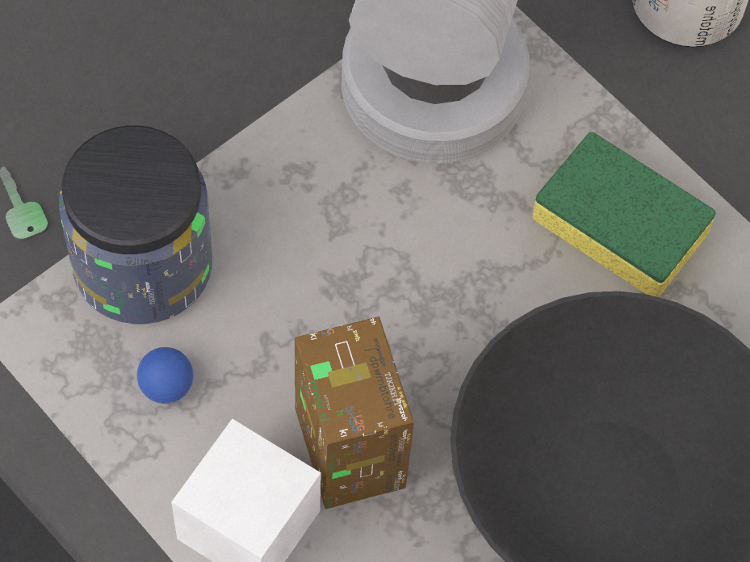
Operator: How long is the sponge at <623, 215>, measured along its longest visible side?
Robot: Around 3.8 inches long.
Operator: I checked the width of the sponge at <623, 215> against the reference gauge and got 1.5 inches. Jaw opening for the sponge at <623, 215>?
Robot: You said it's 1.5 inches.
